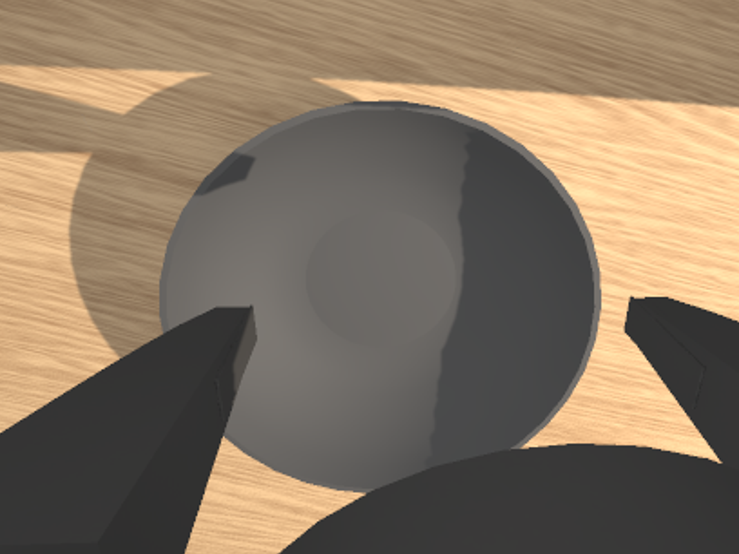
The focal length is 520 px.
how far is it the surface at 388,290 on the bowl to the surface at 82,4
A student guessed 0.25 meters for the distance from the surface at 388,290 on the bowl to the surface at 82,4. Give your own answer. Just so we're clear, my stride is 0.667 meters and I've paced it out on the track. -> 0.19 meters
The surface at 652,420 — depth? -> 0.317 meters
